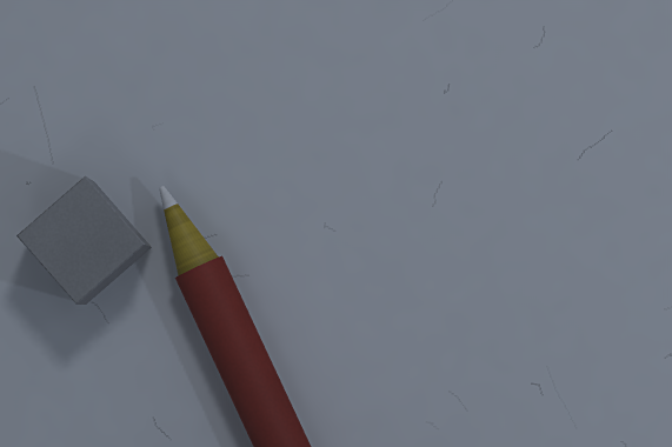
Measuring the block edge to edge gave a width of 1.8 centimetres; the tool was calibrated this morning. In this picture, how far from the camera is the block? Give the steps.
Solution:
Real span = 1.8 cm (given)
Edges: (48, 272), (119, 210)
Span in the image = sqrt((119 - 48)^2 + (272 - 210)^2) = 94 px
Focal length ≈ 1860 px
Distance = focal length * real span / span in the image = 1860 * 1.8 / 94 = 35.6 cm
